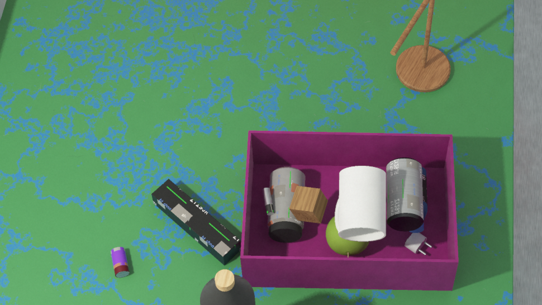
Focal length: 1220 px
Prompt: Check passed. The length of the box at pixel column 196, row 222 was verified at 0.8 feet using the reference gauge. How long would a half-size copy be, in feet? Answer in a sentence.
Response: That would be 0.4 feet.

